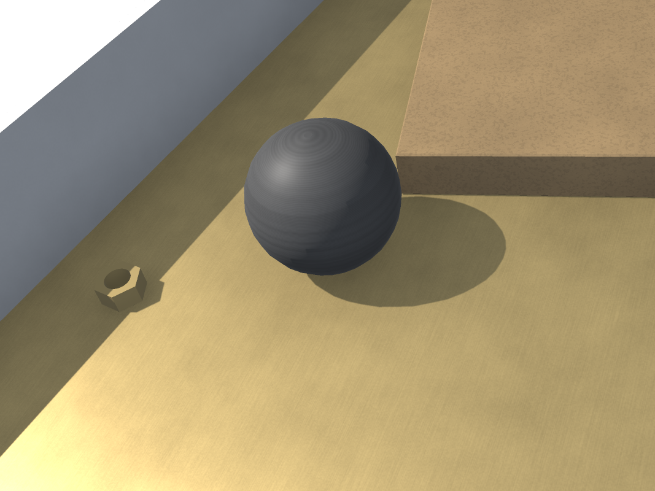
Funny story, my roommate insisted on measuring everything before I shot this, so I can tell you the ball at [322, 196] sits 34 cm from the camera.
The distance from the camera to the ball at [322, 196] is 34 cm.
